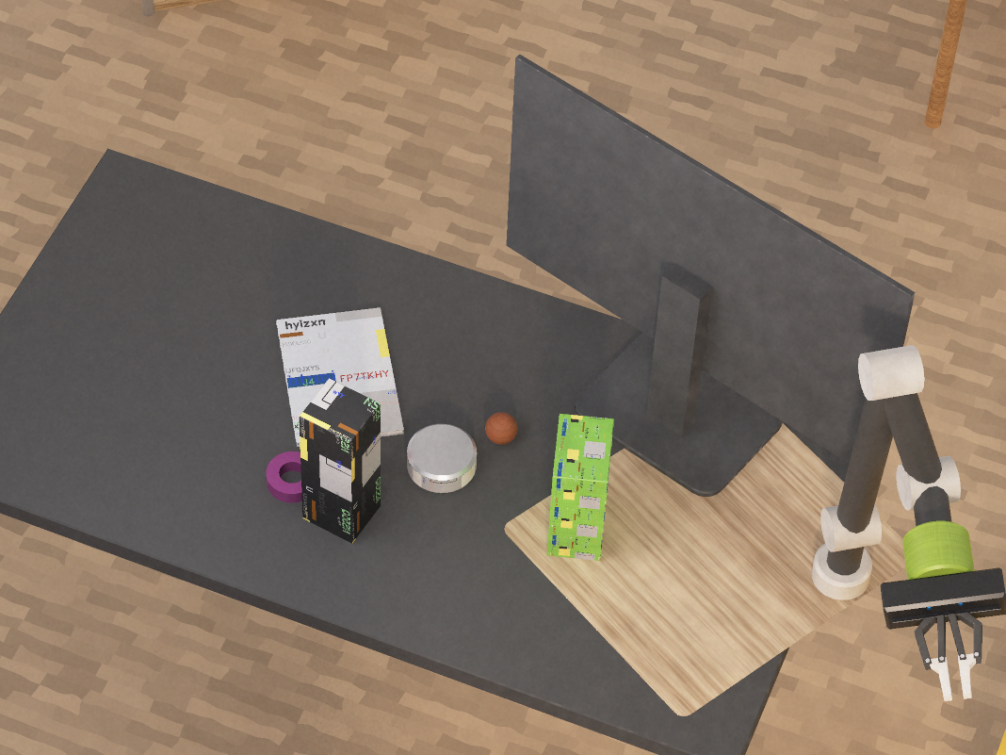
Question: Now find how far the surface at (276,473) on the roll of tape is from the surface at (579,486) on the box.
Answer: 40 centimetres

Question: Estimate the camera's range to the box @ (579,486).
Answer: 356 centimetres

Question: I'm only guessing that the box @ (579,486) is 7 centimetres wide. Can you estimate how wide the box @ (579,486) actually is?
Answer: 6 centimetres

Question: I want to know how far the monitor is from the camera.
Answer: 358 centimetres

